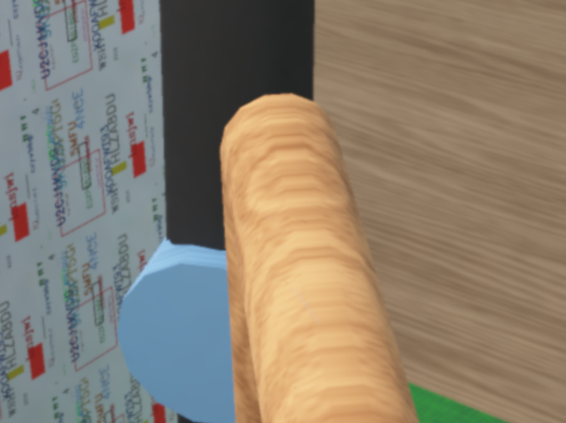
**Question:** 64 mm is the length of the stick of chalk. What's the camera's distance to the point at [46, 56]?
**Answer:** 608 mm

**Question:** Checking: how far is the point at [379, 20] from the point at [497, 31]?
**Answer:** 186 mm

